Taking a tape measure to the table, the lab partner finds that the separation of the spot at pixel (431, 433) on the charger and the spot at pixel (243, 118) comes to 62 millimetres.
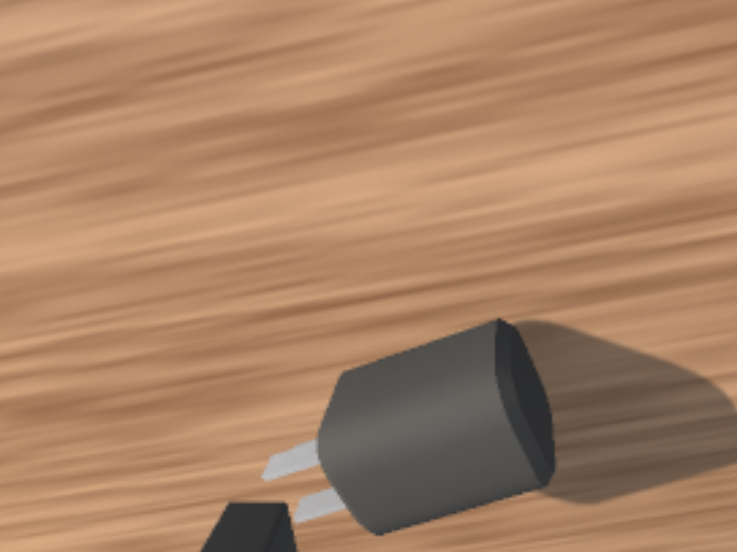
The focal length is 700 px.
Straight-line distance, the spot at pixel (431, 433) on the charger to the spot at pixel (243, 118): 62 millimetres.
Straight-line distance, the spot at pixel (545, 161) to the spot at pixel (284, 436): 82 millimetres.
